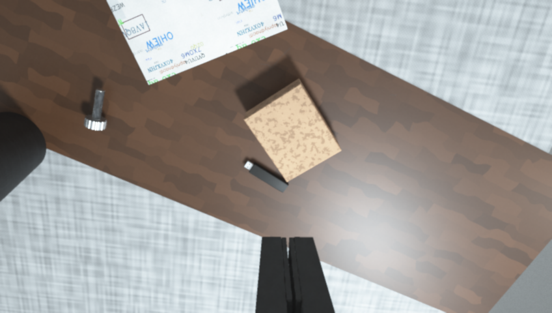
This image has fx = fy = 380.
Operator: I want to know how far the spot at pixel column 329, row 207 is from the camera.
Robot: Around 15.8in.
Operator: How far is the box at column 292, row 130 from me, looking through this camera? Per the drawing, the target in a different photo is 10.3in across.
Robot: Around 13.4in.
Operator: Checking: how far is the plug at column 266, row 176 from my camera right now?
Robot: Around 15in.
